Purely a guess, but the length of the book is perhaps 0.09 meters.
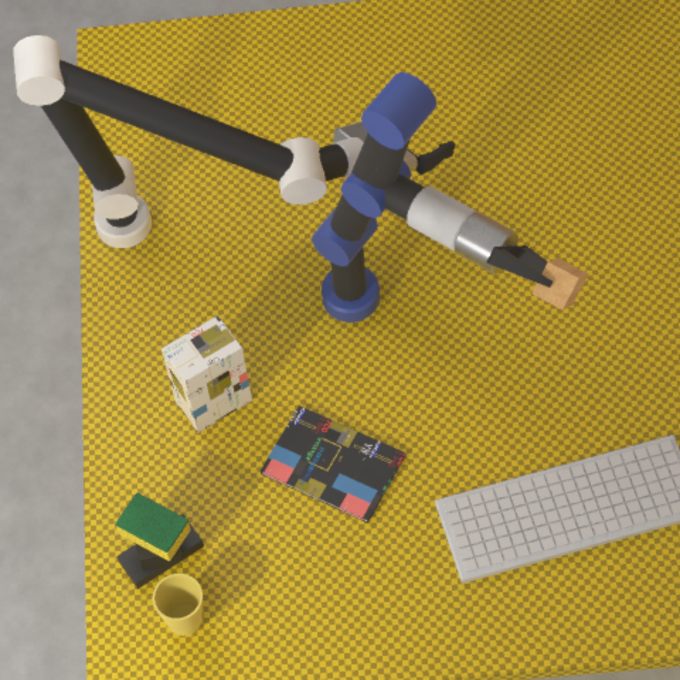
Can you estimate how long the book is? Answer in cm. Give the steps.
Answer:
Distance from the camera ≈ 302.6 cm
Edges: (279, 438), (387, 488)
Apparent span = √((387 − 279)² + (488 − 438)²) = 119 px
Focal length ≈ 2090 px
Actual span = distance from the camera × apparent span / focal length = 302.6 × 119 / 2090 = 17.2 cm
